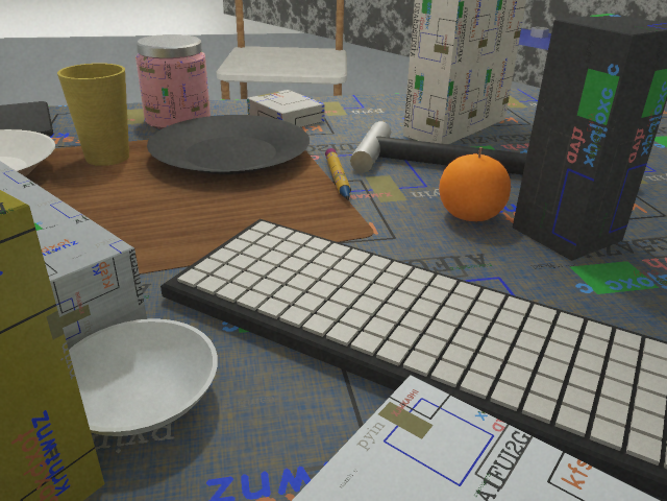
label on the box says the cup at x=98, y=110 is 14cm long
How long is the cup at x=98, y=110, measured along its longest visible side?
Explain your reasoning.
Real span: about 14.0 cm (your figure)
No estimate is needed, so the answer is 14.0 cm.
